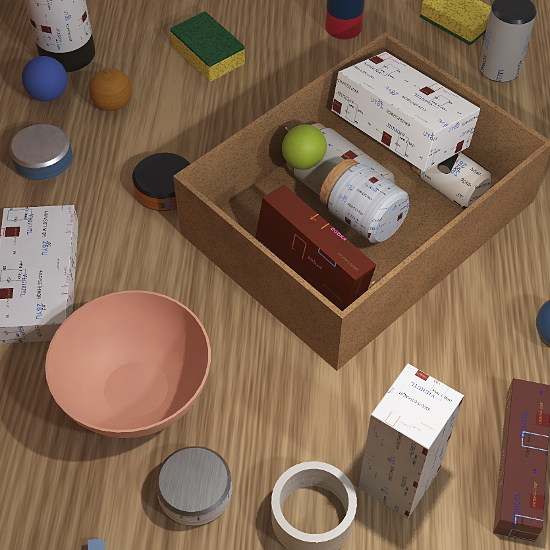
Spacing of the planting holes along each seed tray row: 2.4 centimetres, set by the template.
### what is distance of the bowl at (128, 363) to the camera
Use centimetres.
121.5

